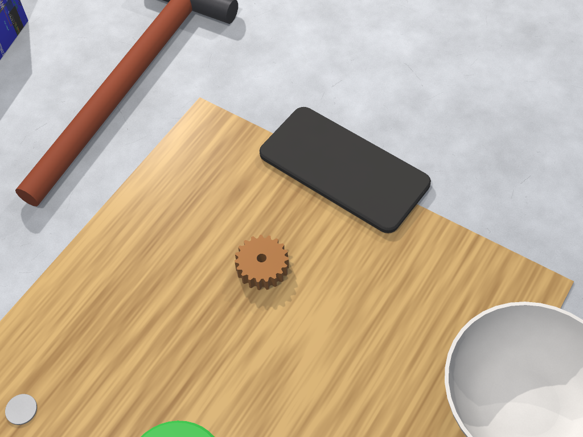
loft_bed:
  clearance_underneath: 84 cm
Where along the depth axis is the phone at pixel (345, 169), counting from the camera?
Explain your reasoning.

Actual size ≈ 15.5 cm
Edges: (278, 127), (413, 208)
Size in the image = √((413 - 278)² + (208 - 127)²) = 157 px
Focal length ≈ 800 px
Distance = focal length · actual size / size in the image = 800 · 15.5 / 157 = 79.0 cm
